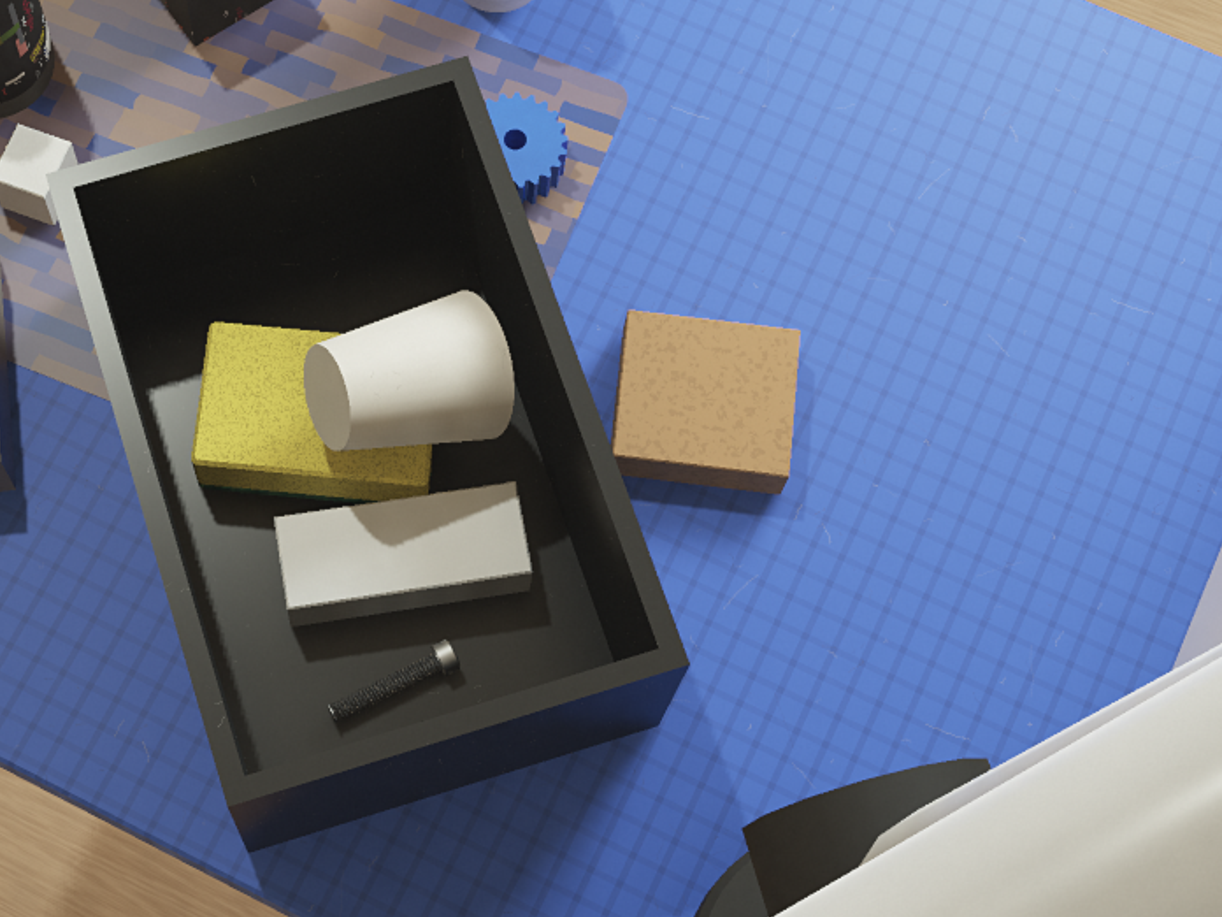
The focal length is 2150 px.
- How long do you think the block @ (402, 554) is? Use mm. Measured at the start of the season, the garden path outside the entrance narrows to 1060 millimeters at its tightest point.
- Looks like 114 millimeters.
